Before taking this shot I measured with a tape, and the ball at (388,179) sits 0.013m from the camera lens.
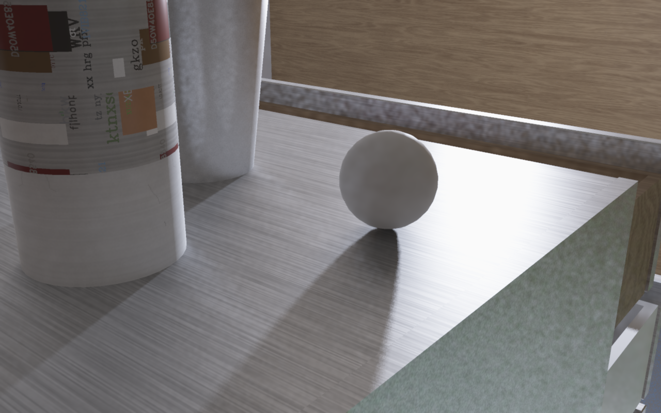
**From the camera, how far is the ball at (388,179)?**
I think there's been a mix-up: it looks like 0.263m, not 0.013m.

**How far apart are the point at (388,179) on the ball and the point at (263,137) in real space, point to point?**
Around 0.174m

